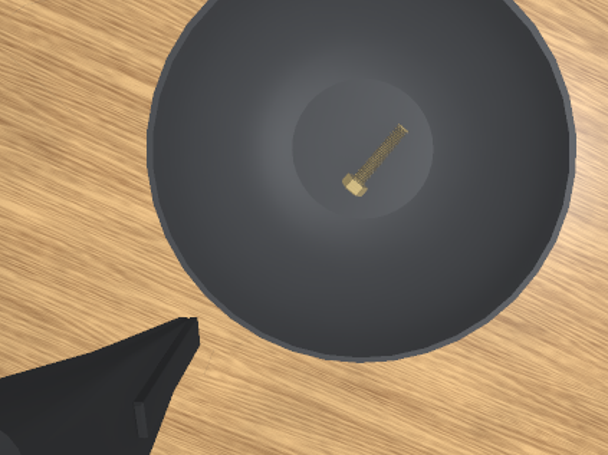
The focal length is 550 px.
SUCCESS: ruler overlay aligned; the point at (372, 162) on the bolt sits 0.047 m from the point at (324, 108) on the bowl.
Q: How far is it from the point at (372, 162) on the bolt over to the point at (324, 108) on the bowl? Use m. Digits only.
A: 0.047
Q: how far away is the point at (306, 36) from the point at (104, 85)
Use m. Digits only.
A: 0.139
